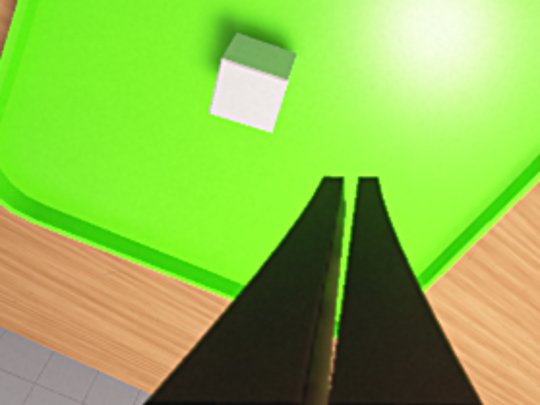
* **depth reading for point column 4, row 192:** 29.7 centimetres
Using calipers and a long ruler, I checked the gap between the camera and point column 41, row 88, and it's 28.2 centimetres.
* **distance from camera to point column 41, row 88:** 28.2 centimetres
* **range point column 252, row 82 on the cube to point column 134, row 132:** 8.6 centimetres
